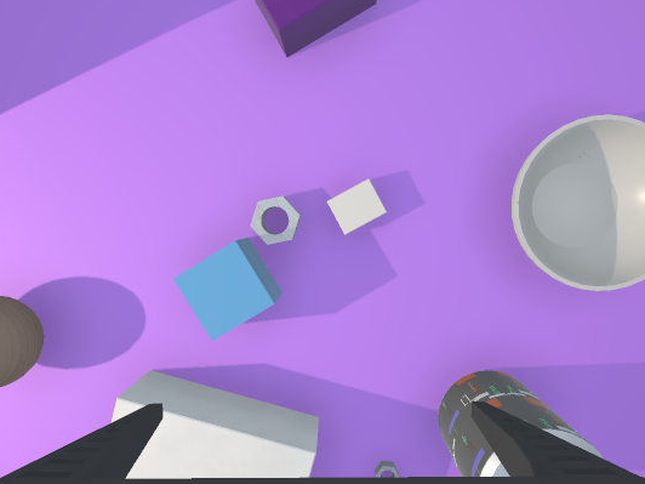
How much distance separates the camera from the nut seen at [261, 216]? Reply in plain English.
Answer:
Depth: 13.7in.
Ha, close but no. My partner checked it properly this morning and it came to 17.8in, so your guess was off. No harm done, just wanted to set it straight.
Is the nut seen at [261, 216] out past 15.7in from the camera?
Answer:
yep
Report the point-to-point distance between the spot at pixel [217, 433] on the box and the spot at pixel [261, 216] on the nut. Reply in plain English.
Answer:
It comes to 7.7in.
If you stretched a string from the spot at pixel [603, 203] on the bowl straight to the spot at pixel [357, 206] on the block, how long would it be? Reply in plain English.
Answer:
I get 9.2in.
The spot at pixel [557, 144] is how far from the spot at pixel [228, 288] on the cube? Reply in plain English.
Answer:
Straight line: 12.6in.
